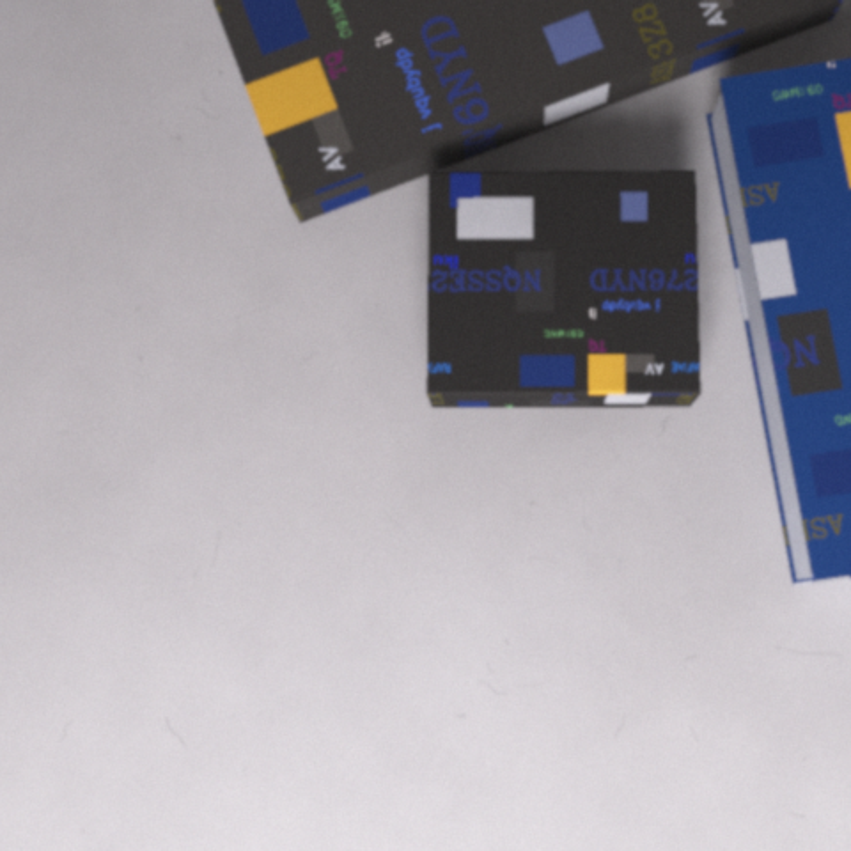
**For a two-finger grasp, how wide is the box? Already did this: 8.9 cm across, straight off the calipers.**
8.9 cm

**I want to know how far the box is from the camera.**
approx. 42.5 cm

